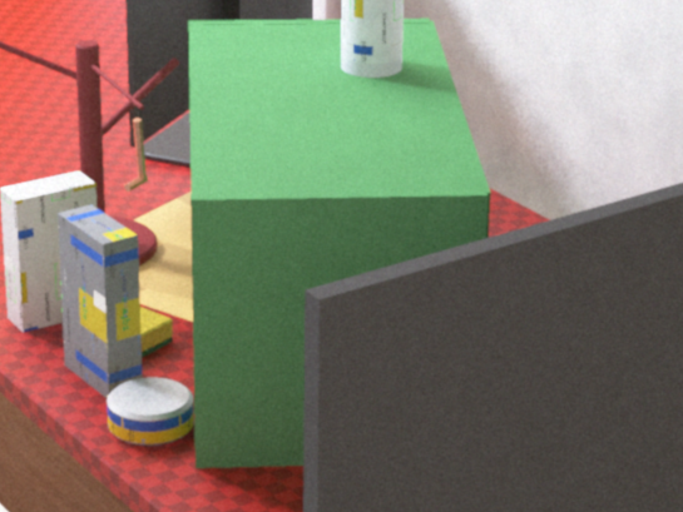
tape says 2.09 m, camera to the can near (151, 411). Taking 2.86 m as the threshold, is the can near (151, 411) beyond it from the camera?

No.

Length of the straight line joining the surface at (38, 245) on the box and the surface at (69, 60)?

0.87 m.

